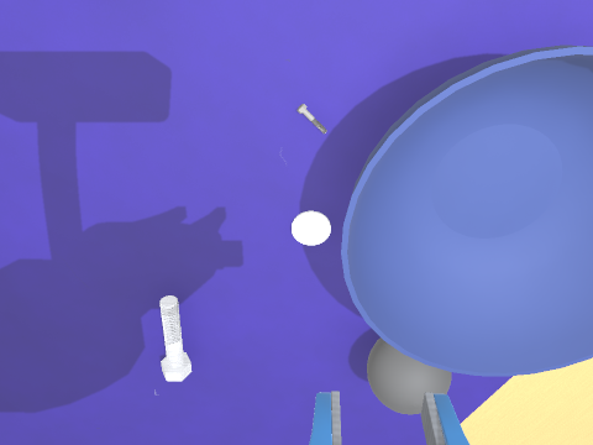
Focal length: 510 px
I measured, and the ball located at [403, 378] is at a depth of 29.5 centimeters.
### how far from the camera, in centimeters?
29.5

